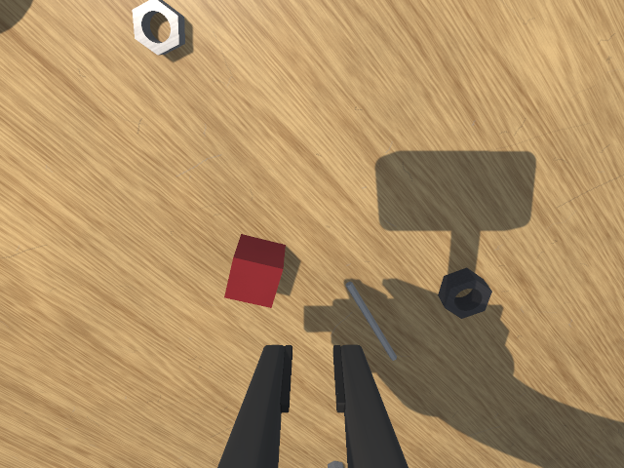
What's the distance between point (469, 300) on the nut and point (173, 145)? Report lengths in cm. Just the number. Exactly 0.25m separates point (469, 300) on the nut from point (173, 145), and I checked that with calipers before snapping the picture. 25
